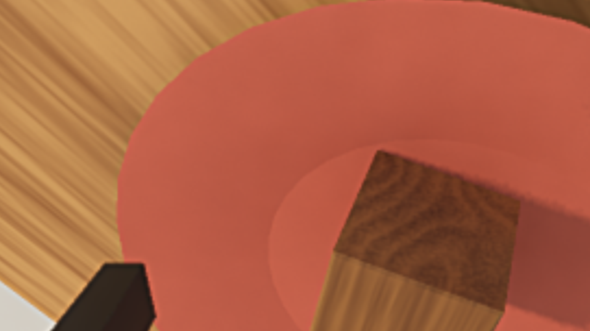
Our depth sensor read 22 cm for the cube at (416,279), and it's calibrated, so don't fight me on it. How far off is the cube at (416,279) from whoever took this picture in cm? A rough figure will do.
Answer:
Depth: 22 cm.
